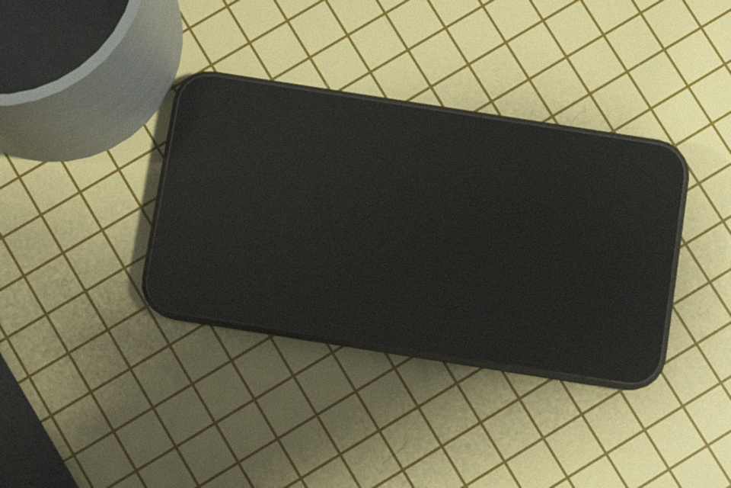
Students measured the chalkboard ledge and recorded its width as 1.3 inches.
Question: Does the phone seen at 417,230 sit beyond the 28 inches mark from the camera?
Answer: No.

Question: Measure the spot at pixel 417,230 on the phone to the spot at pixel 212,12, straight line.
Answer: 3.7 inches or so.

